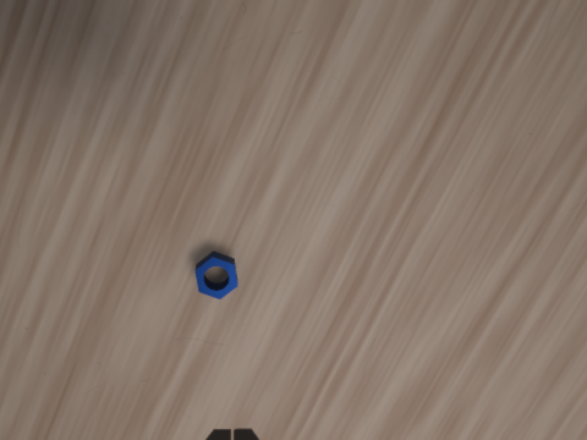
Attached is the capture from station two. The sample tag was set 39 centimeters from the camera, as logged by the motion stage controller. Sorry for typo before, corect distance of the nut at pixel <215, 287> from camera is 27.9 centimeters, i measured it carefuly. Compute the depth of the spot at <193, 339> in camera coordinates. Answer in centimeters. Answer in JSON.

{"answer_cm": 29.4}

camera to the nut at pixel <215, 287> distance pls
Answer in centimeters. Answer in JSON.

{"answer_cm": 27.9}

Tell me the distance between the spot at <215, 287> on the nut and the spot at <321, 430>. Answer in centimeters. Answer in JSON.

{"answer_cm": 12.7}

